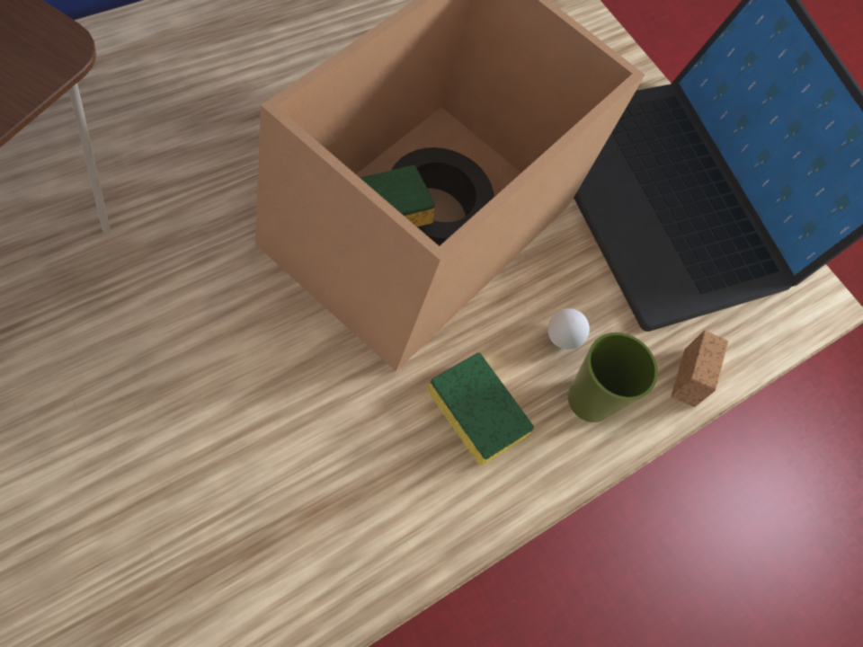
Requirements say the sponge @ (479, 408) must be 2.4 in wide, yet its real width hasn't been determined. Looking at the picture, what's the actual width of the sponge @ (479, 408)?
Approximately 2.6 in

